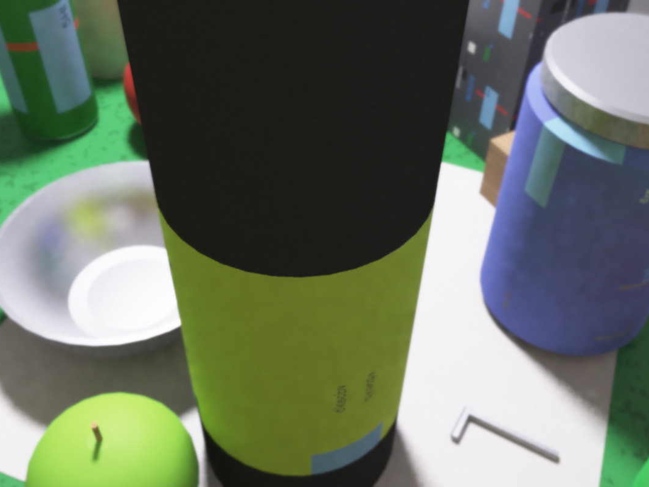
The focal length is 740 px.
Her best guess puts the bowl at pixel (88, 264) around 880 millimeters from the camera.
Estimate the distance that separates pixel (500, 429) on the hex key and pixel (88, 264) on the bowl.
Around 232 millimeters.
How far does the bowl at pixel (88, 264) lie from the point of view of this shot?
The camera is 404 millimeters from the bowl at pixel (88, 264).
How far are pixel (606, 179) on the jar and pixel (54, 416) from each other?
Estimated: 265 millimeters.
